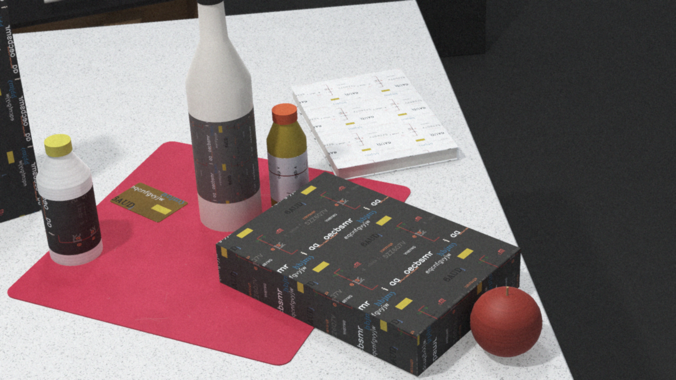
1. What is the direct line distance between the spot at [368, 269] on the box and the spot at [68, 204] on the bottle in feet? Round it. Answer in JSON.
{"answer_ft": 1}
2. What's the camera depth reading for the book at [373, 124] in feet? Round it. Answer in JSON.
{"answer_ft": 6}
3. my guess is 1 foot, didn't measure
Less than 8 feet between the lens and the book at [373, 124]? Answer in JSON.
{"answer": true}
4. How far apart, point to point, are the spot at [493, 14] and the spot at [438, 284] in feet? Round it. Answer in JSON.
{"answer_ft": 8}
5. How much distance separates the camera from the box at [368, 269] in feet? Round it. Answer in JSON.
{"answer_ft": 5}
